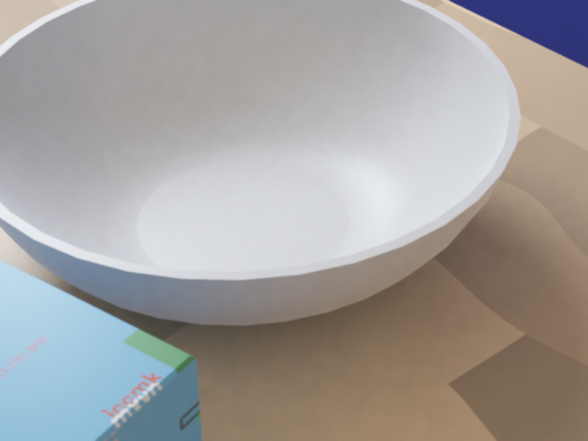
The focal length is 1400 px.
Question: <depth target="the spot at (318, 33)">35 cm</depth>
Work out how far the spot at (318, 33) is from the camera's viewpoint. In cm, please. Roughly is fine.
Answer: Depth: 35 cm.

